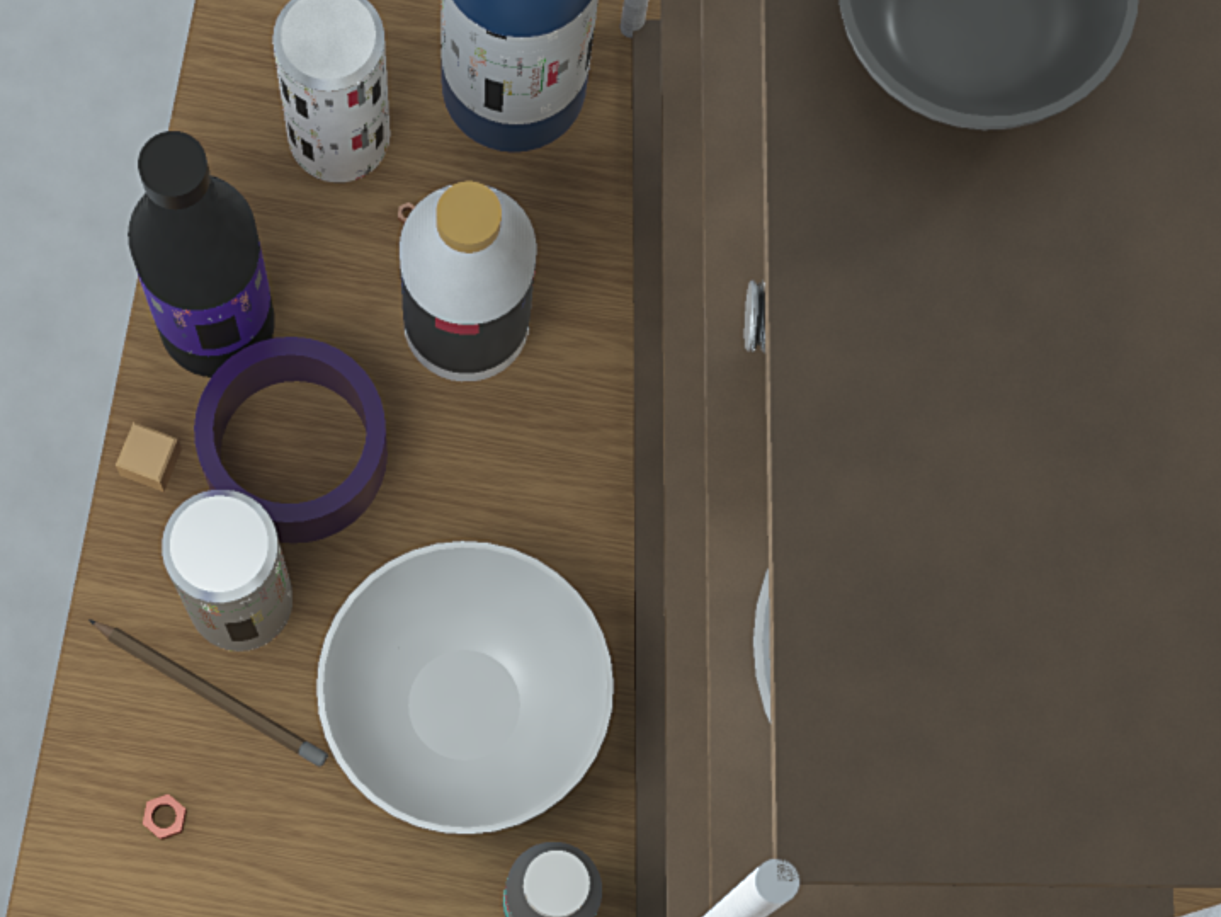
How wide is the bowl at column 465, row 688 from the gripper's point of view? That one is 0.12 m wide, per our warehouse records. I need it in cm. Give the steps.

Real span ≈ 12.0 cm (your figure)
Answer: 12.0 cm
